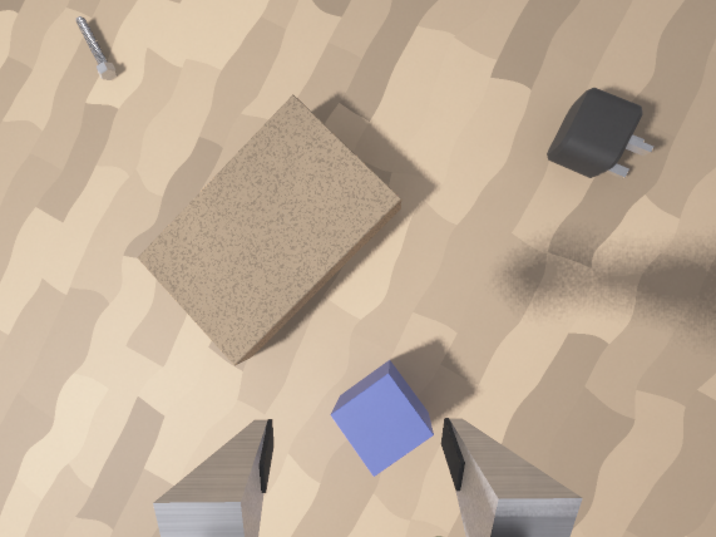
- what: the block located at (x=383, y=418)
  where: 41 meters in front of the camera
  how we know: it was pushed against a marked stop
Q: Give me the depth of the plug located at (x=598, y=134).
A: 0.261 meters
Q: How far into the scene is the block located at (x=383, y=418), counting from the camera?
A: I think there's been a mix-up: it looks like 0.257 meters, not 41 meters.
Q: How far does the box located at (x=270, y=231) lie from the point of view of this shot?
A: 0.277 meters
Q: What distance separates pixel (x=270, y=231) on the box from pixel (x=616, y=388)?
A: 0.261 meters
